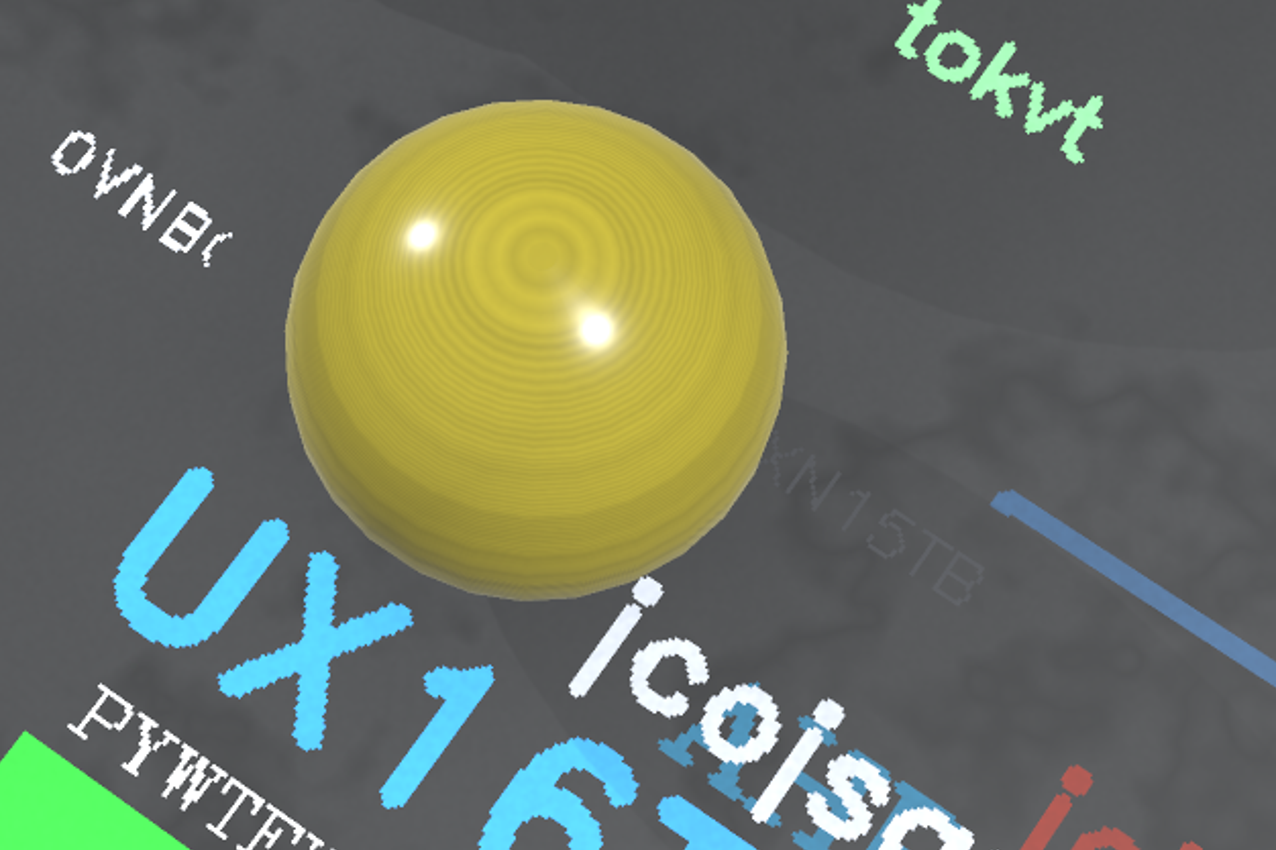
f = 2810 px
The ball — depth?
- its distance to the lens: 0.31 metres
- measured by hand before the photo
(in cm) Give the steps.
Depth = 31.0 cm (from the question)
No estimate is needed, so the answer is 31.0 cm.
